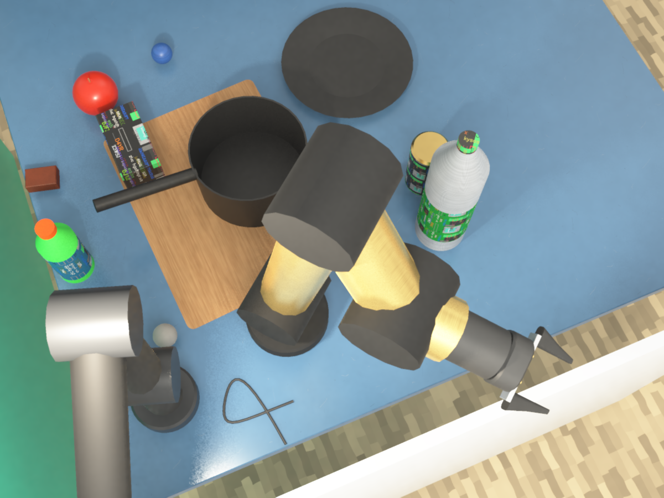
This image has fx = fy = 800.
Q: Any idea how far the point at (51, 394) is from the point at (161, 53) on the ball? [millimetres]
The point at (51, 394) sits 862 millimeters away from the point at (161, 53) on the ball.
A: 862 millimeters.
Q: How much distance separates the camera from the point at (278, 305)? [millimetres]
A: Approx. 1141 millimeters.
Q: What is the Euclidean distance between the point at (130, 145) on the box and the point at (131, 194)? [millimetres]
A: Approx. 139 millimeters.
